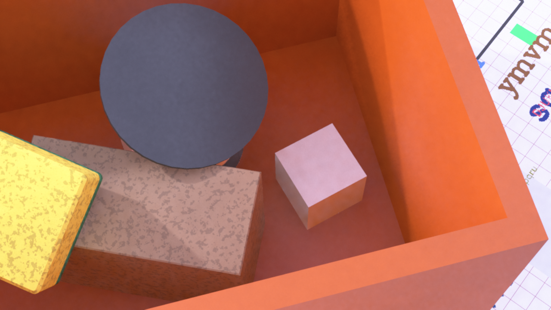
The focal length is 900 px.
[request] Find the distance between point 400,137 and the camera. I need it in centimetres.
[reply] About 55.4 cm
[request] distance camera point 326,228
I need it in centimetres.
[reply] About 62.1 cm
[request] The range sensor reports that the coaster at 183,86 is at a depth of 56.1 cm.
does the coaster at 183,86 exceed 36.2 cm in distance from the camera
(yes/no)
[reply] Yes
